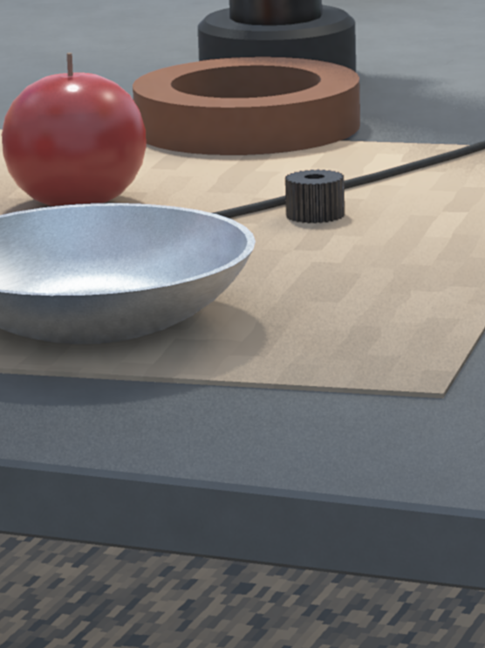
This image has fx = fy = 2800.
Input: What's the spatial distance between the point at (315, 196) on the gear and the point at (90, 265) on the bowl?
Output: 13 cm
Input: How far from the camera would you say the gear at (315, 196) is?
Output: 123.6 cm
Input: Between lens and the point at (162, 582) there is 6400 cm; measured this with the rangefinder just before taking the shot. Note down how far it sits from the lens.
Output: About 267.8 cm, going by the photo. Is 6400 cm a typo?
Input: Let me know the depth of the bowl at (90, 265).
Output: 115.2 cm
